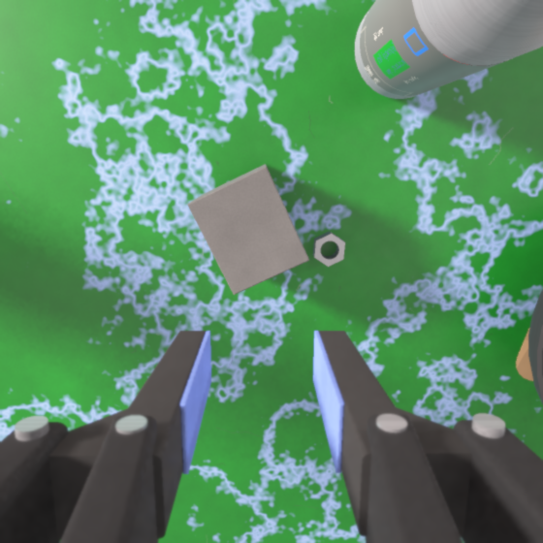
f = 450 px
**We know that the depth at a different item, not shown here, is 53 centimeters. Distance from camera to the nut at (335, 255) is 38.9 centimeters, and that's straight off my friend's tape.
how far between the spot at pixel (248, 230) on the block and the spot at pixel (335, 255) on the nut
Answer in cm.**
10.8 centimeters

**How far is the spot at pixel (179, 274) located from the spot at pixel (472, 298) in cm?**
26.5 centimeters

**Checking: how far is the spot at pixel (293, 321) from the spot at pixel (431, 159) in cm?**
18.3 centimeters

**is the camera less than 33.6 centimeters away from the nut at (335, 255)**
no

